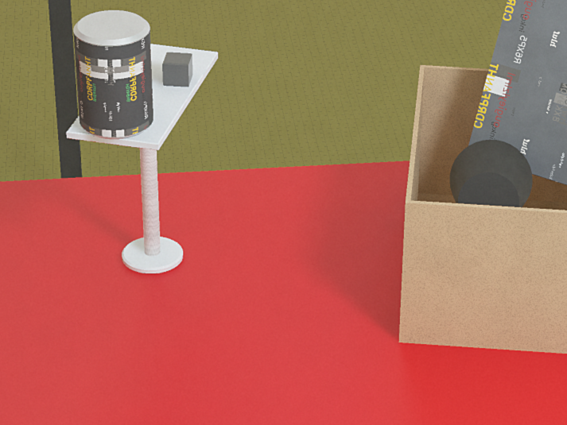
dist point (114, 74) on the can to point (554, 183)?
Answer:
0.59 meters.
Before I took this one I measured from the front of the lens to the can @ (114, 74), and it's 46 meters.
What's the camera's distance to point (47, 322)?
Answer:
1.83 meters.
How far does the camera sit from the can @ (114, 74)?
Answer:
That 46 meters doesn't fit this picture. I'd estimate 1.69 meters.
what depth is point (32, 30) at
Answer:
4.42 meters.
